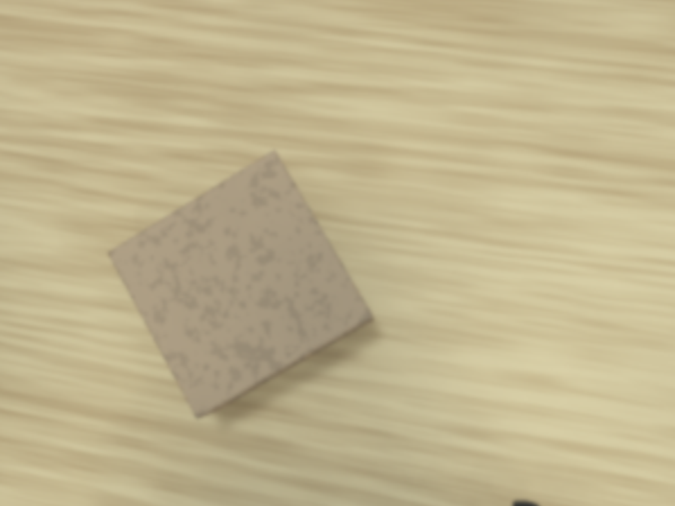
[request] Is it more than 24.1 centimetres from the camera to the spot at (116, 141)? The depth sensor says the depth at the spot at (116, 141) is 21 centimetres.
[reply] no
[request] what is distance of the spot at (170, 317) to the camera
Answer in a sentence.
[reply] The depth of the spot at (170, 317) is 17.9 centimetres.
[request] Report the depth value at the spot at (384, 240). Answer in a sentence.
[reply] The spot at (384, 240) sits 20 centimetres from the camera.
